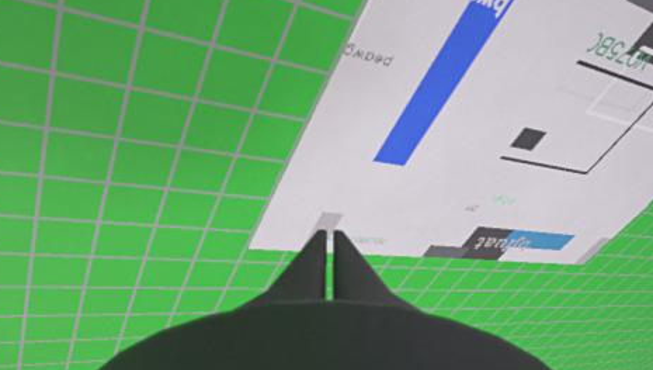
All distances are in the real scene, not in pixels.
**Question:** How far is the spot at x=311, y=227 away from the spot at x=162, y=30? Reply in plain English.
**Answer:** Just about 3.9 inches.

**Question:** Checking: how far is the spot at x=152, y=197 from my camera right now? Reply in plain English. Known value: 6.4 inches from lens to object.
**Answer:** From what you told me, 6.4 inches.

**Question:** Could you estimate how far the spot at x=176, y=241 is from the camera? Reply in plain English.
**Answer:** The camera is 7.1 inches from the spot at x=176, y=241.

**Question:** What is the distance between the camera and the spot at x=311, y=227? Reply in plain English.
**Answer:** That's 7.7 inches.

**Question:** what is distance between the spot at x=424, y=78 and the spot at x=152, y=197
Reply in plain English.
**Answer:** I get 3.8 inches.

